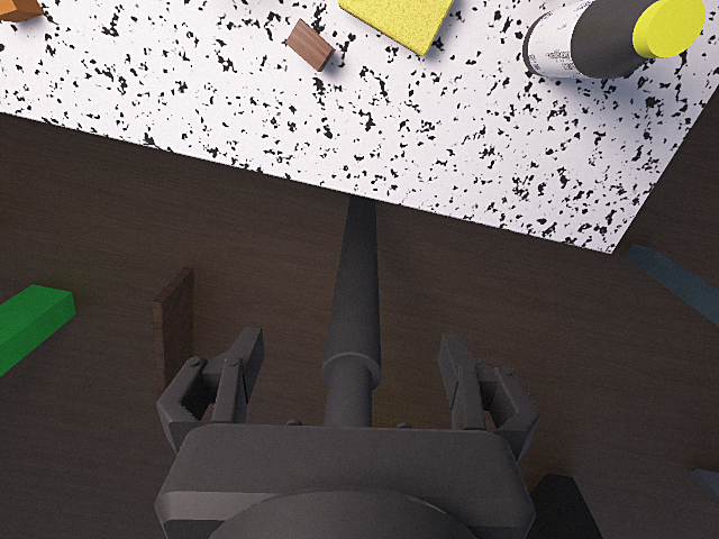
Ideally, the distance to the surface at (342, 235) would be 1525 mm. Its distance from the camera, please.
roughly 1377 mm

